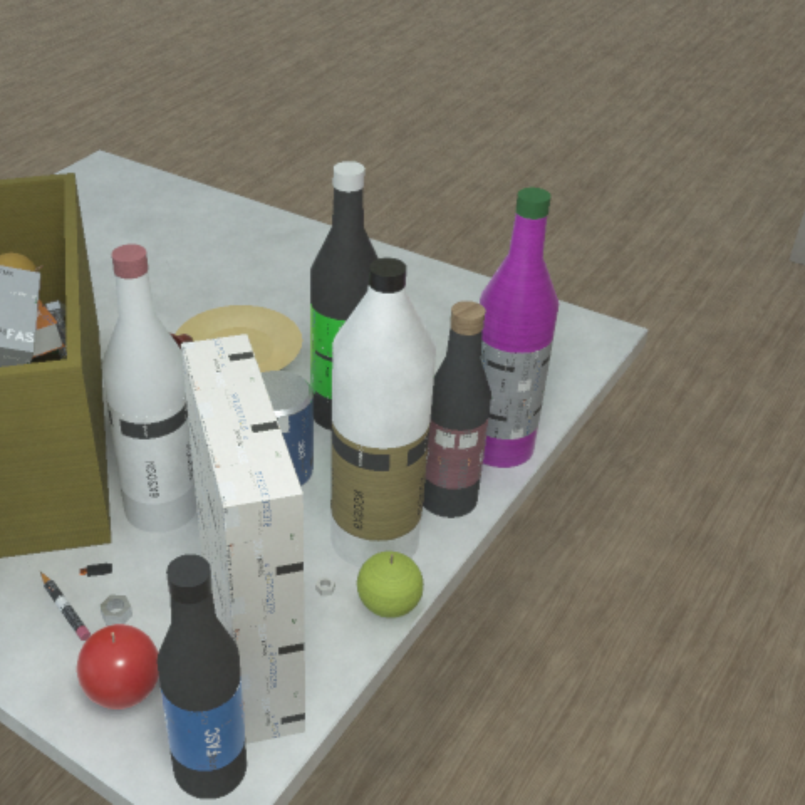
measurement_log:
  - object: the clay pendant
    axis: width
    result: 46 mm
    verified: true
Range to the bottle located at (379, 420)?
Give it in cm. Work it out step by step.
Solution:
Actual size: about 8.4 cm
Edges: (333, 412), (430, 414)
Size in the image = sqrt((430 - 333)^2 + (414 - 412)^2) = 97 px
Focal length: about 1050 px
Distance = focal length * actual size / size in the image = 1050 * 8.4 / 97 = 90.9 cm
